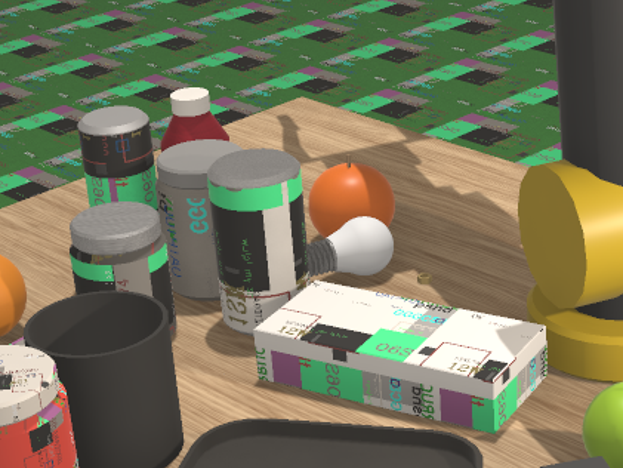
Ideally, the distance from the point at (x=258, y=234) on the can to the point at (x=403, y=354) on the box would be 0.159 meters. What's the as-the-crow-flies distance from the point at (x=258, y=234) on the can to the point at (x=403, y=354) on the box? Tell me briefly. That's roughly 0.15 meters.
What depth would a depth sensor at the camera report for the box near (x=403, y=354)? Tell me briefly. It's 1.064 meters away.
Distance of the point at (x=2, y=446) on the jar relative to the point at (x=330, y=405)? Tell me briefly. 0.25 meters or so.
